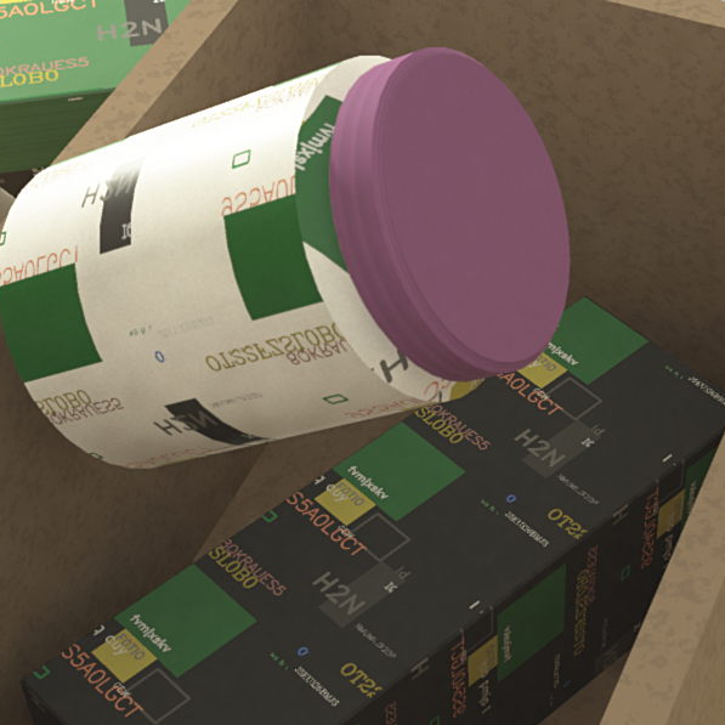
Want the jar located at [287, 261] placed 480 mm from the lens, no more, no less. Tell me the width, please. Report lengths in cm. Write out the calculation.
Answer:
Depth ≈ 43.2 cm
Endpoints: (238, 99), (327, 427)
Apparent span = √((327 - 238)² + (427 - 99)²) = 340 px
Focal length ≈ 1930 px
Real span = depth · apparent span / focal length = 43.2 · 340 / 1930 = 7.6 cm
